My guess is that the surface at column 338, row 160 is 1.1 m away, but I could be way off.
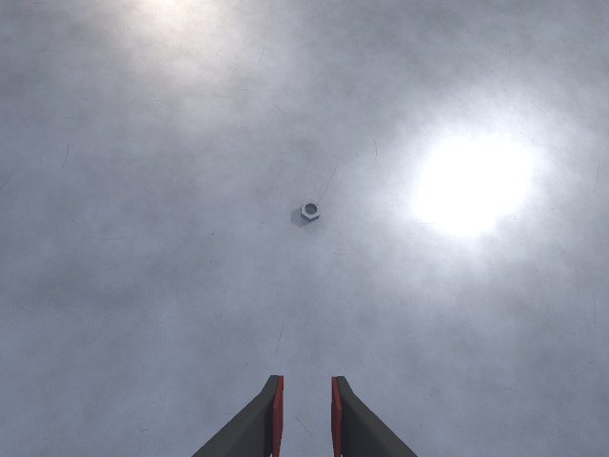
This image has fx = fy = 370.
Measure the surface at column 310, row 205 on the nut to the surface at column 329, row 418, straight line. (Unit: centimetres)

16.7 centimetres

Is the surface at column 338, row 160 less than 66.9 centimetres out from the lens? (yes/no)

Yes

